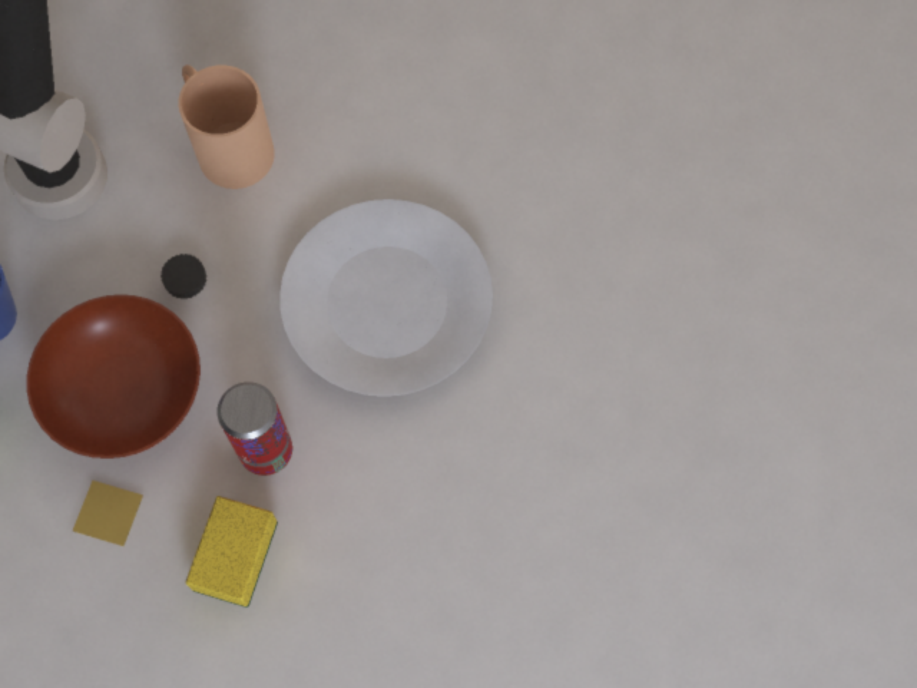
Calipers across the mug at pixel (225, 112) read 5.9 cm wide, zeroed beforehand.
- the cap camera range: 105.4 cm
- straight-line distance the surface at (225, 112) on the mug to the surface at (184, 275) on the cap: 14.2 cm
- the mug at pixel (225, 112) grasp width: 5.9 cm
